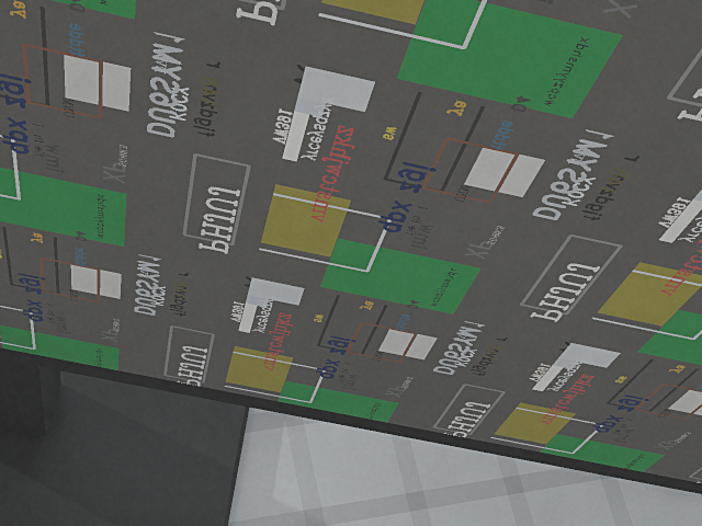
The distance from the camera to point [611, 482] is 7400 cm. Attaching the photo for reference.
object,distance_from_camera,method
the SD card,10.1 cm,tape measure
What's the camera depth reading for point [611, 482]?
7400 cm can't be right. It looks like about 53.4 cm.
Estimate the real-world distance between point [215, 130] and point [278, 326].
9.6 cm.
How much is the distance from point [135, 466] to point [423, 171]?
26.4 cm.
